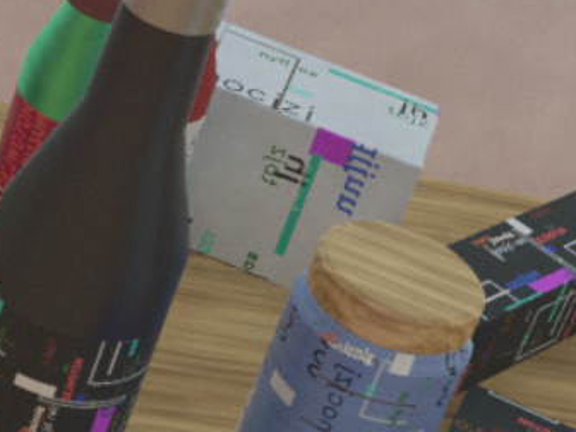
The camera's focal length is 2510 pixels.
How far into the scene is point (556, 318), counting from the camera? around 1.058 metres
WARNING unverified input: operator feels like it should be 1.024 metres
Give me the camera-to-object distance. around 1.058 metres
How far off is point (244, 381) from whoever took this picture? around 0.975 metres
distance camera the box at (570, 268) around 1.056 metres
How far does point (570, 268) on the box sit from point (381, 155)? around 0.105 metres
